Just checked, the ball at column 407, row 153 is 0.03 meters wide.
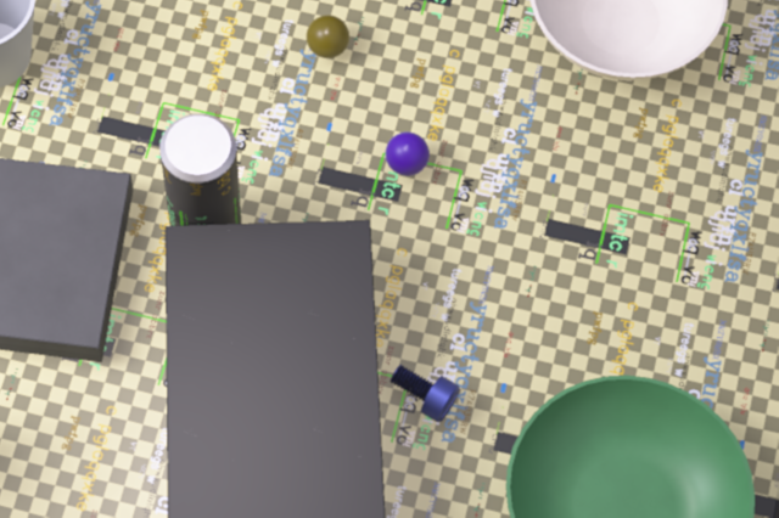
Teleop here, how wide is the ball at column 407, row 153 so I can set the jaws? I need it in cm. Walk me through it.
Actual size: about 3.0 cm (from the question)
There's nothing to calculate: the width is 3.0 cm.
